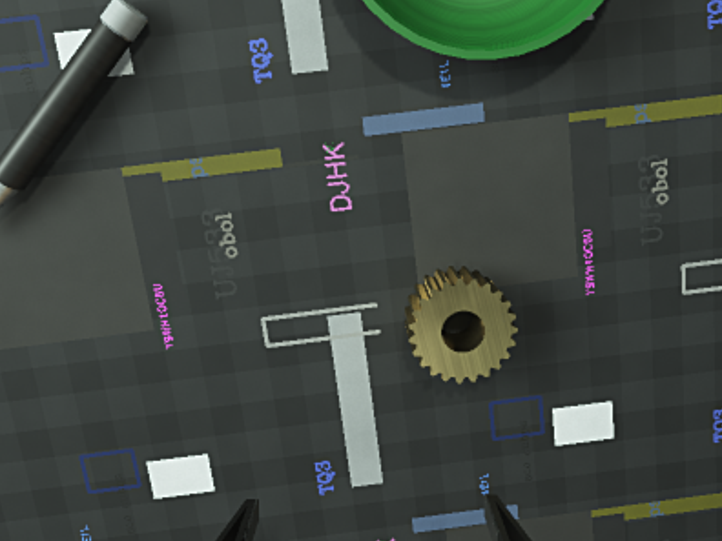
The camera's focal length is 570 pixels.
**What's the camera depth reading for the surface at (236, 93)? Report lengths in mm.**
That's 223 mm.

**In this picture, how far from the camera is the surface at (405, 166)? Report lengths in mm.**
229 mm.

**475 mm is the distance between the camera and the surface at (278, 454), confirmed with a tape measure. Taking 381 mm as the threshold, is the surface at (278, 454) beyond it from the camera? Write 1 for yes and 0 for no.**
1

